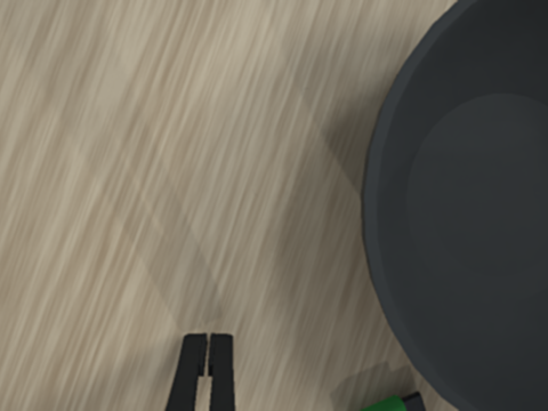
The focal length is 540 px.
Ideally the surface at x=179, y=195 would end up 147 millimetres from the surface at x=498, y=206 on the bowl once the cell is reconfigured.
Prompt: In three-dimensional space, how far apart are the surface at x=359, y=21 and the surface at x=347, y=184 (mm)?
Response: Going straight from the surface at x=359, y=21 to the surface at x=347, y=184 covers 50 millimetres.

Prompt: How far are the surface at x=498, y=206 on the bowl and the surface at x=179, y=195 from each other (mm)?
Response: Between the surface at x=498, y=206 on the bowl and the surface at x=179, y=195, the distance is 102 millimetres.

